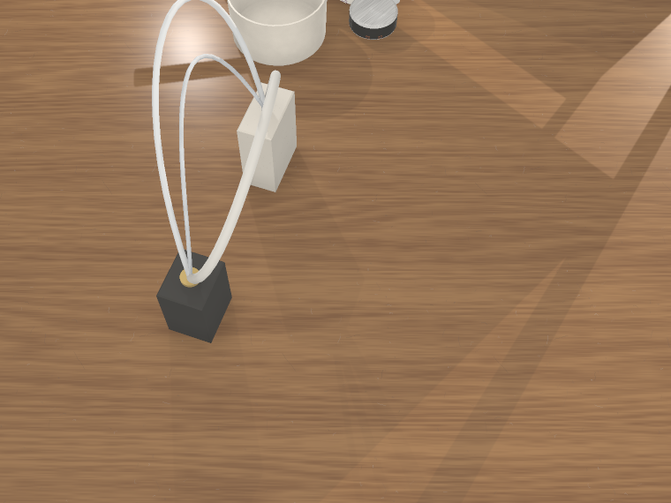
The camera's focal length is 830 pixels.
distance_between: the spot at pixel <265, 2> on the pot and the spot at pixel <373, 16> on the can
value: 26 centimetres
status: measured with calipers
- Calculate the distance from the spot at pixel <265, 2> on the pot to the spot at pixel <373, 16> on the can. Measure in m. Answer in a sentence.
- From the spot at pixel <265, 2> on the pot to the spot at pixel <373, 16> on the can it is 0.26 metres.
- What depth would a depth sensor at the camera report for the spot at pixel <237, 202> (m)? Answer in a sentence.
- The z-distance from the camera to the spot at pixel <237, 202> is 1.312 metres.
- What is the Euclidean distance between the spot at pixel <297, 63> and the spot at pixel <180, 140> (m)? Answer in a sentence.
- The 3D distance between the spot at pixel <297, 63> and the spot at pixel <180, 140> comes to 0.61 metres.
